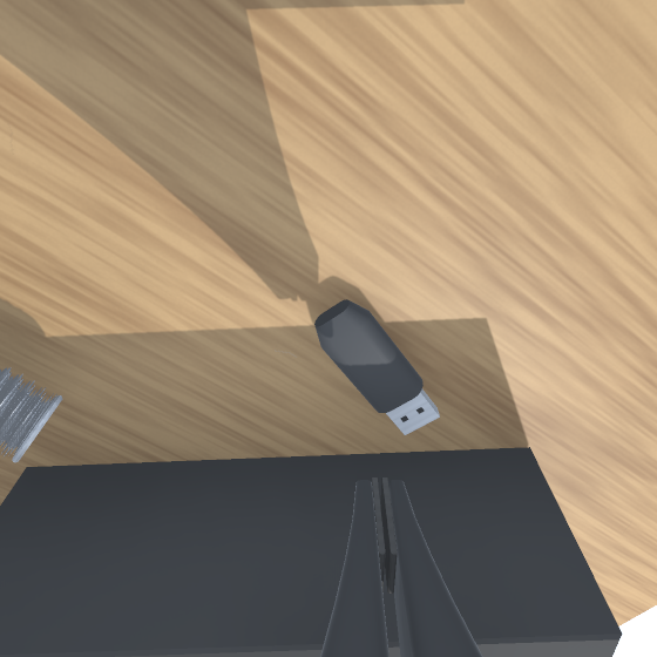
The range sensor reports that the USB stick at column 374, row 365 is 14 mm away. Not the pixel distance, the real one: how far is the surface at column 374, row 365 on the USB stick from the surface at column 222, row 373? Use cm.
Roughly 4.5 cm
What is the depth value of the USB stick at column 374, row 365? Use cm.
Roughly 13.6 cm. The 14 mm figure must have the wrong number or unit.
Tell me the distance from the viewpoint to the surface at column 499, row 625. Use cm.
Roughly 11.5 cm
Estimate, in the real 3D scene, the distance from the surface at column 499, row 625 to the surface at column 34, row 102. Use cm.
Roughly 15.4 cm
